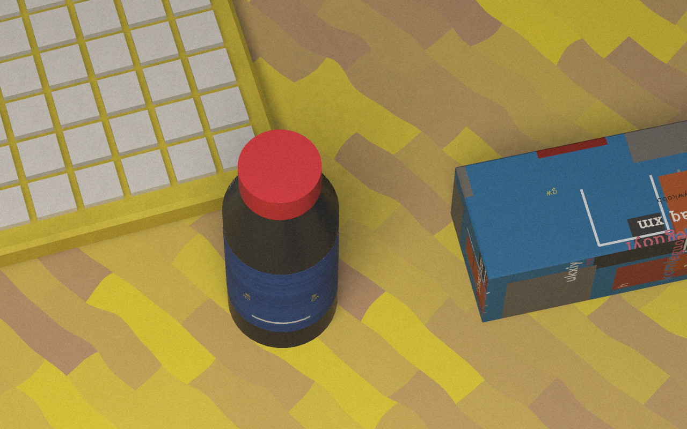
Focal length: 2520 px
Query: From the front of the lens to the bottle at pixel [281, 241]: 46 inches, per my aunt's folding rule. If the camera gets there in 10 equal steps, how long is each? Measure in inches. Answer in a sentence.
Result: That would be 4.6 inches.
